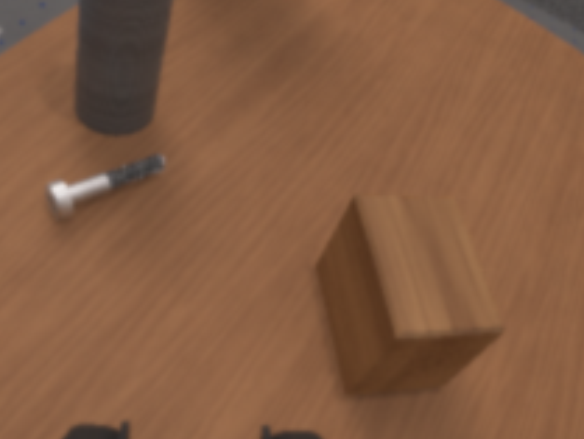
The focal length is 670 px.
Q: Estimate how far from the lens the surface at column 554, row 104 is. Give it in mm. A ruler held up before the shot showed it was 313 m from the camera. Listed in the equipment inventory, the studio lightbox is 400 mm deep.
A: It looks closer to 313 mm, so I'd double-check that 313 m.
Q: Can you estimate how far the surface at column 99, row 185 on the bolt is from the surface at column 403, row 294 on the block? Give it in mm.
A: 97 mm
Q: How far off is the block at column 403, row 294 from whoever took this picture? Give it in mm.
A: 166 mm
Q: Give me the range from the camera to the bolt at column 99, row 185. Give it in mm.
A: 198 mm
